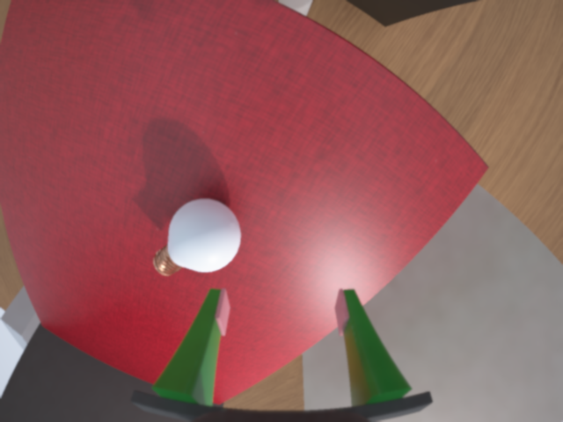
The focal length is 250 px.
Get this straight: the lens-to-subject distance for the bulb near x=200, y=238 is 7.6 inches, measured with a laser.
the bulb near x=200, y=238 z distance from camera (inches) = 7.6
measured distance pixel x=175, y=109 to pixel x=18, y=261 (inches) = 20.3
